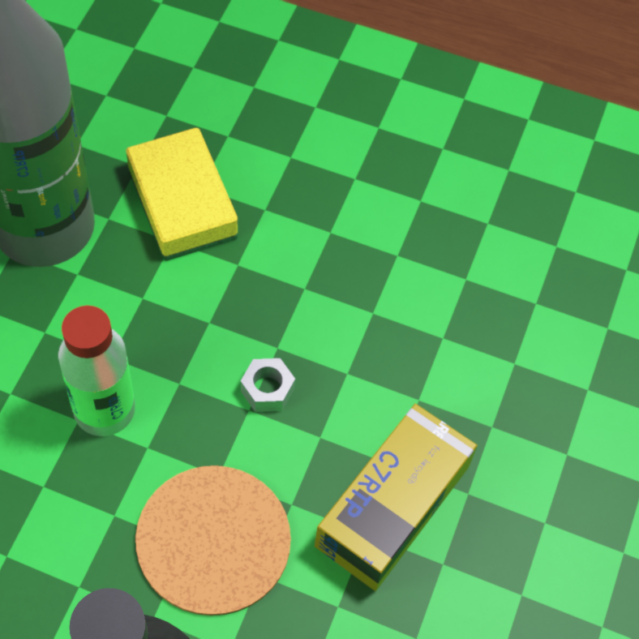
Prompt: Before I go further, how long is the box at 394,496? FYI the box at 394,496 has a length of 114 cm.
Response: It looks closer to 114 millimetres, so I'd double-check that 114 cm.

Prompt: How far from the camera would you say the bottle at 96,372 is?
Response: Around 799 millimetres

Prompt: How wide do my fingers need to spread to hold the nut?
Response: Around 36 millimetres

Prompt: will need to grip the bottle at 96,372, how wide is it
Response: Around 41 millimetres

